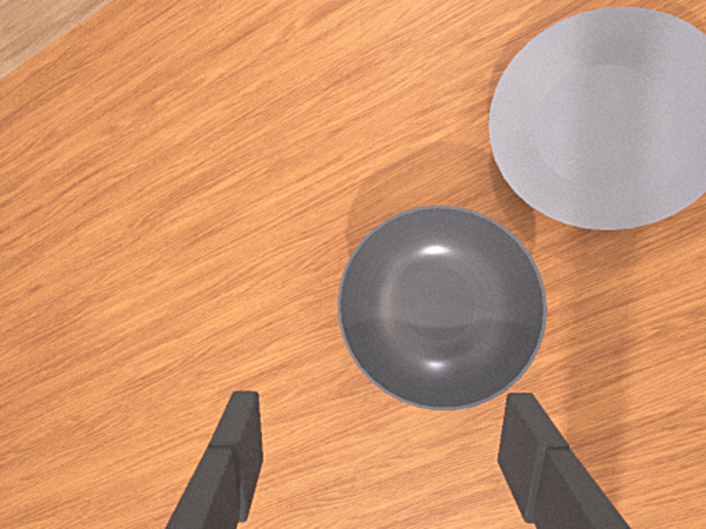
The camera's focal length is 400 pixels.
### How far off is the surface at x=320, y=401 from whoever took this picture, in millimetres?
441mm

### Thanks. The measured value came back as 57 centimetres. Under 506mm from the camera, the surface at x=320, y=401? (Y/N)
N

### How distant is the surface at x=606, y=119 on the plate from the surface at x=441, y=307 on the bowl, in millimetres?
313mm

